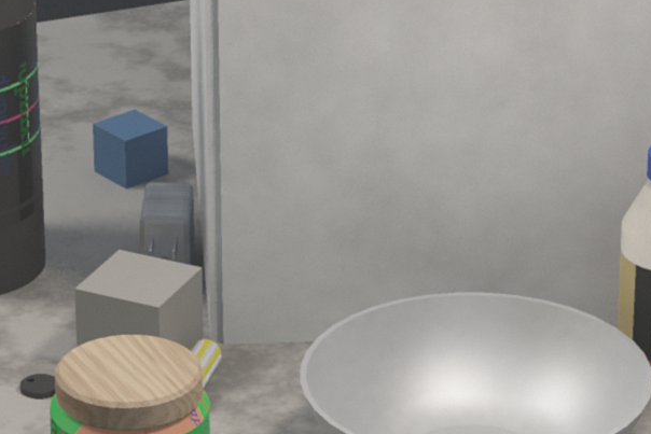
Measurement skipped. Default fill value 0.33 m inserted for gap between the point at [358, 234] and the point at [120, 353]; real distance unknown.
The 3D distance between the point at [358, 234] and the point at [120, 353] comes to 0.25 m.
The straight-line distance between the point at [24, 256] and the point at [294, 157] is 0.19 m.
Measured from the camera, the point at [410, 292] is 1.89 m away.
